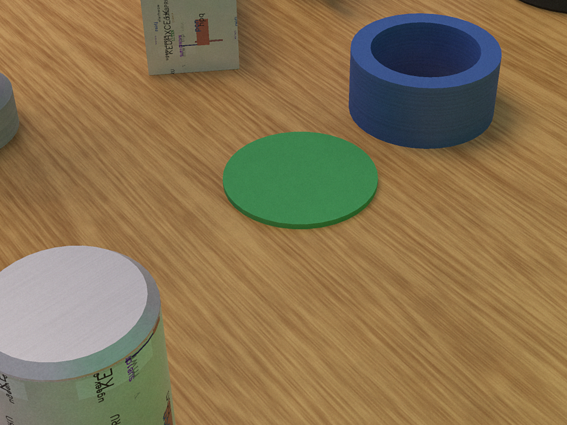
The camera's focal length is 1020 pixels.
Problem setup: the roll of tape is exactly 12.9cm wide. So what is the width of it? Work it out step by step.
Actual size = 12.9 cm (from the question)
Answer: 12.9 cm
